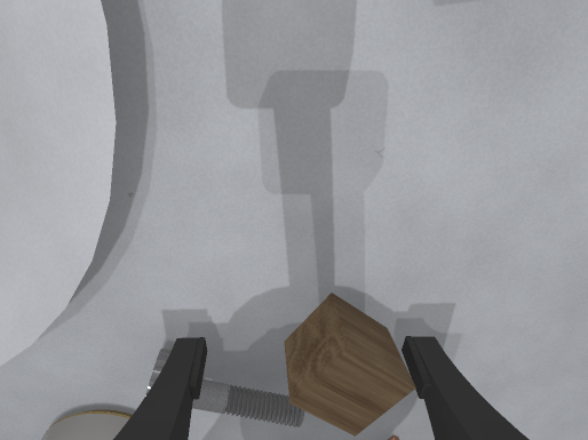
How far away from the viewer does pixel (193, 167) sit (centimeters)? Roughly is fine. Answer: That's 10 centimeters.
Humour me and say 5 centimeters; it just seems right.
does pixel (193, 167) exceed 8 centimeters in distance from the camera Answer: Yes
